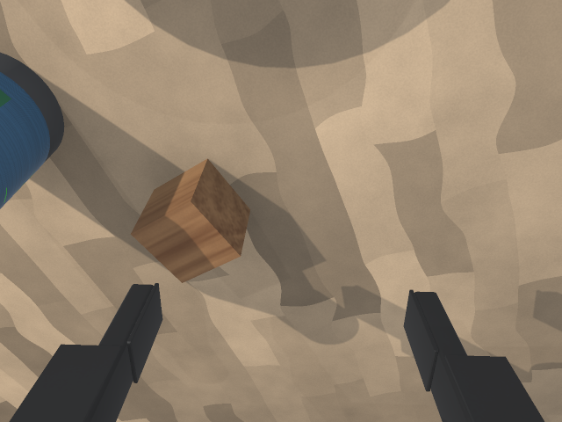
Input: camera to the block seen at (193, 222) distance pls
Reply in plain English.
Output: Approximately 21 centimeters.
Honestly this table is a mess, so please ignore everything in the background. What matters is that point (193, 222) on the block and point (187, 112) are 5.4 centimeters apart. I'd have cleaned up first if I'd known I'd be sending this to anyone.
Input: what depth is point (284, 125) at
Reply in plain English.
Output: It's 22 centimeters away.
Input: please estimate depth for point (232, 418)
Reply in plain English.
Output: The camera is 38.9 centimeters from point (232, 418).
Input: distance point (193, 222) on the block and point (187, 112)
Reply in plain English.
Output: It's 5.4 centimeters, as stated.
